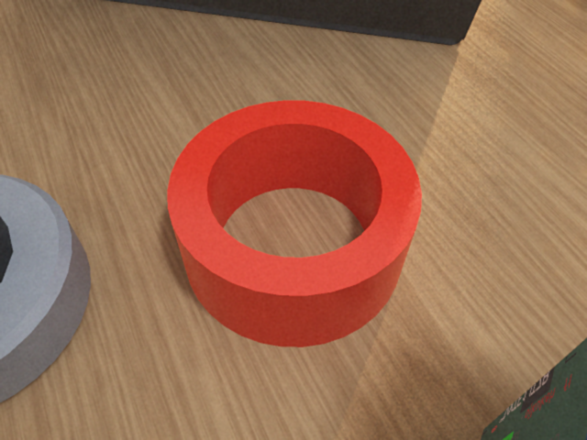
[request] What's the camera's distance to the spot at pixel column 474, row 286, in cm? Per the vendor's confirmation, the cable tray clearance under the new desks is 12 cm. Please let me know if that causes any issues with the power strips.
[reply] 25 cm.
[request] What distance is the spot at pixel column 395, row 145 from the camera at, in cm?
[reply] 23.9 cm.
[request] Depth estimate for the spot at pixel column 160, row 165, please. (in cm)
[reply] 29.5 cm.
